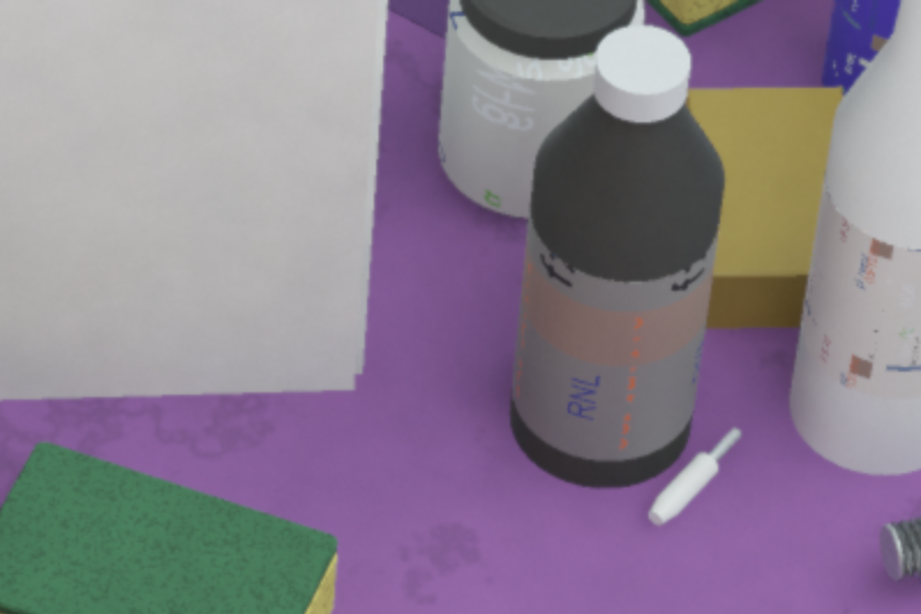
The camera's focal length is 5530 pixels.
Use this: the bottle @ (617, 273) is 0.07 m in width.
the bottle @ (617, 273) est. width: 0.07 m.
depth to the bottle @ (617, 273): 2.09 m.
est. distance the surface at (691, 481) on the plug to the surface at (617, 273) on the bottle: 0.12 m.
